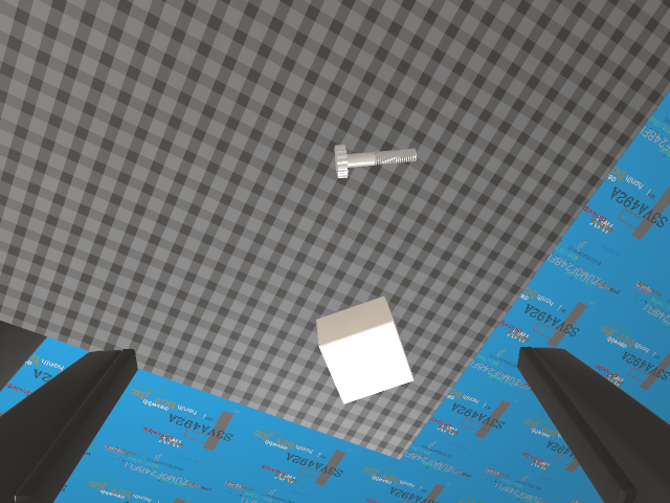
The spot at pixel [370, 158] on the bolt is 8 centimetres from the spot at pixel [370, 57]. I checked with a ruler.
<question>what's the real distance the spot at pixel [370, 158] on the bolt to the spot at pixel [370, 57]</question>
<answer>8 centimetres</answer>
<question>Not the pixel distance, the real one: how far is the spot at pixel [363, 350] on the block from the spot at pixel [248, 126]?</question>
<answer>roughly 22 centimetres</answer>
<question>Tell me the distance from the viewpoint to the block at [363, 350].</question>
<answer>roughly 43 centimetres</answer>
